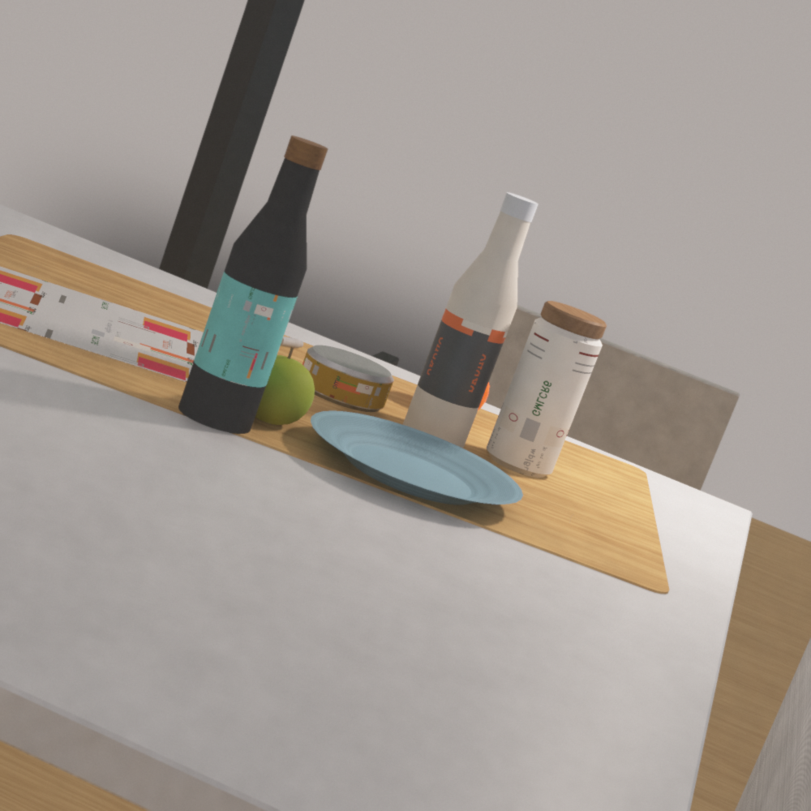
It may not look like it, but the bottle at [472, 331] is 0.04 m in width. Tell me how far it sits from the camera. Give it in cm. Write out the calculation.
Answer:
Actual span ≈ 4.0 cm (your figure)
Opposite edges: (447, 305), (508, 328)
Span in pixels = √((508 − 447)² + (328 − 305)²) = 65 px
Focal length ≈ 1700 px
Depth = focal length × actual span ÷ span in pixels = 1700 × 4.0 ÷ 65 = 104.6 cm
